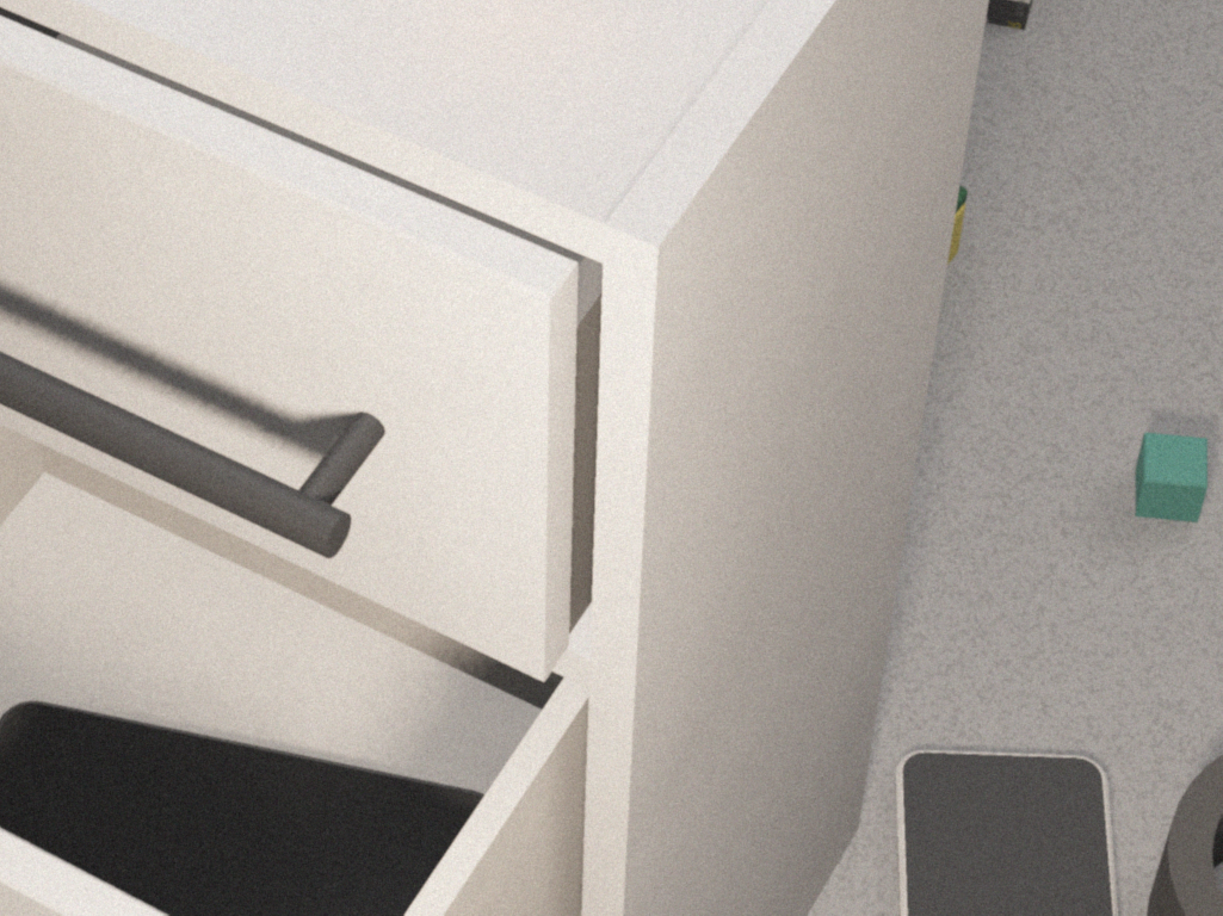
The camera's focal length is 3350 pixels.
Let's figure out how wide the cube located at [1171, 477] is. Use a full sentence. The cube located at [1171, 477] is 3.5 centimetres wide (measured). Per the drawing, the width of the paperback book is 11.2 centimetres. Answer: Measured across, the cube located at [1171, 477] comes to 3.5 centimetres.
